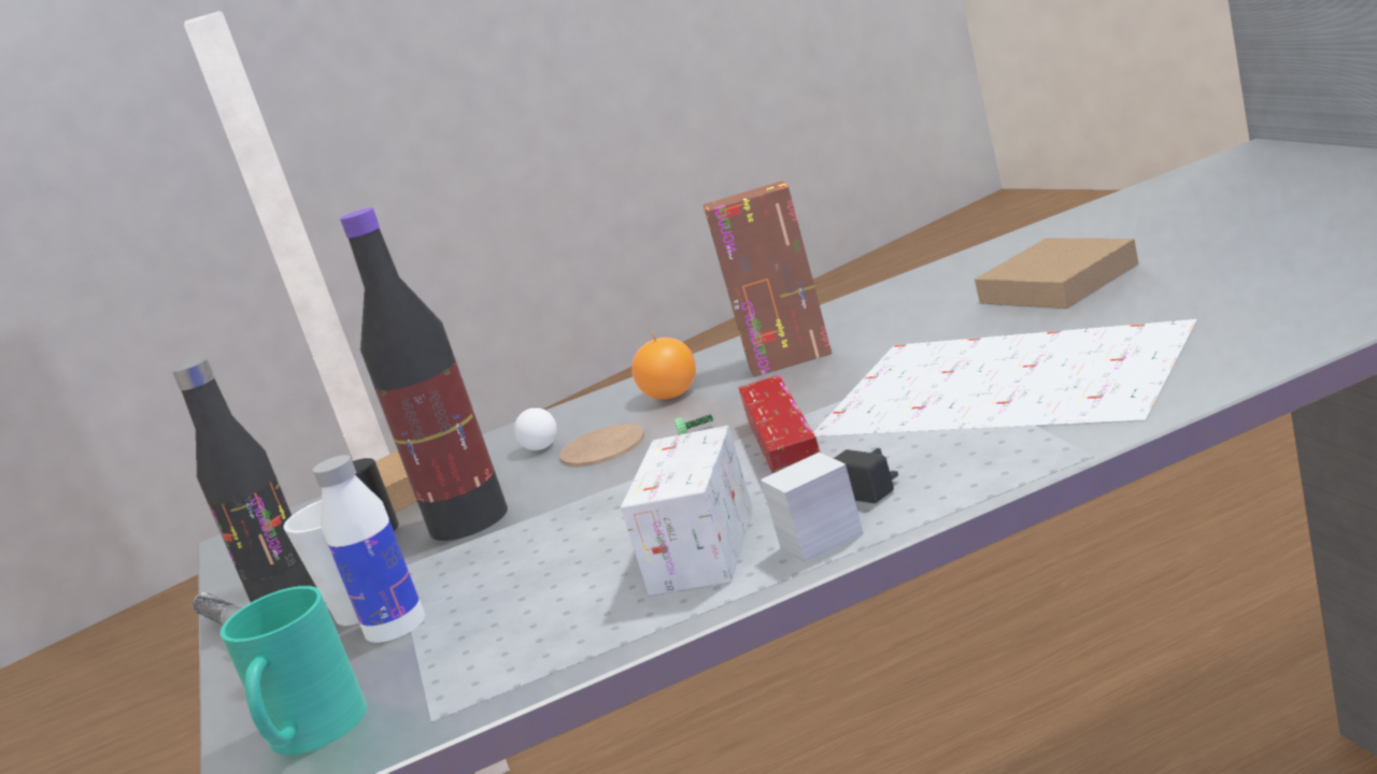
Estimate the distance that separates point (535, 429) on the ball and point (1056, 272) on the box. 0.5 m.
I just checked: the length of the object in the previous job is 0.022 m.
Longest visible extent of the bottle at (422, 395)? 0.3 m.
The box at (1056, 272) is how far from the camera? 1.4 m.
